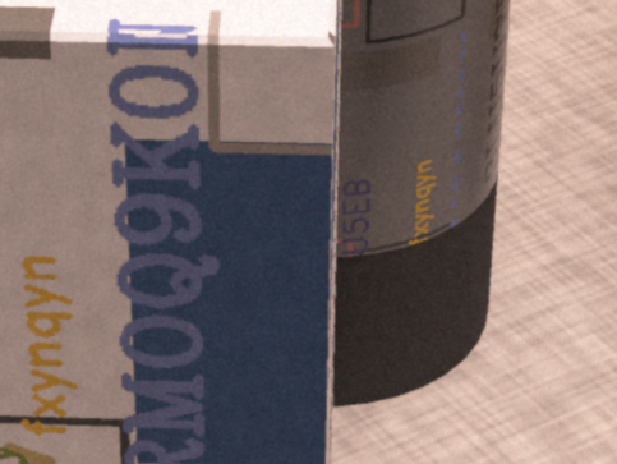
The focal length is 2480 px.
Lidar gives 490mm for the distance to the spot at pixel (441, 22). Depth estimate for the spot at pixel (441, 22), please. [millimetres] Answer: The spot at pixel (441, 22) is at a depth of 490mm.
